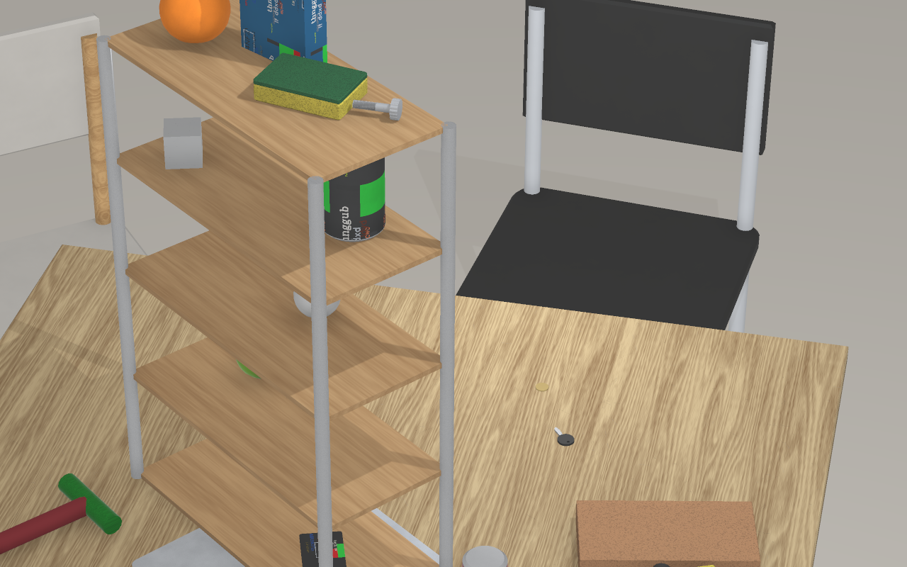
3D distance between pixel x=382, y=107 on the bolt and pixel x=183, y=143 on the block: 0.3 m
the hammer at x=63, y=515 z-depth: 3.2 m
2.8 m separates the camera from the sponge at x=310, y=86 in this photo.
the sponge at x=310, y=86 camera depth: 2.8 m
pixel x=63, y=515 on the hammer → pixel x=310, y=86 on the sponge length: 0.7 m
